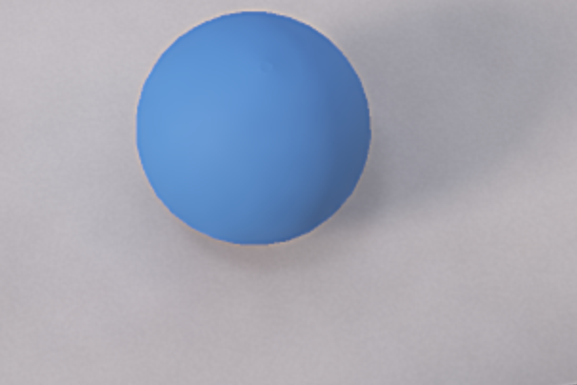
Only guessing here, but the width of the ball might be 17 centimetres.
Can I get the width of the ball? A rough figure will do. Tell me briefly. Around 4 centimetres, I'd say.
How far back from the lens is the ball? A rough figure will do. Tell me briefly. It's roughly 34 centimetres from the lens.
